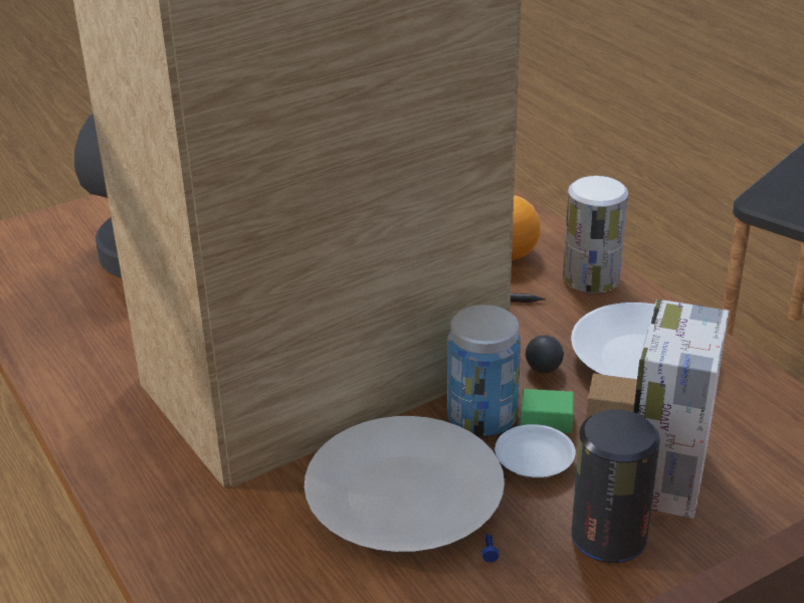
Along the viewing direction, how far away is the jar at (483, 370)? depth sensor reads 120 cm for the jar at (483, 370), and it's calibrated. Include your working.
Depth ≈ 120.0 cm, as given
There's nothing to calculate: the depth is 120.0 cm.
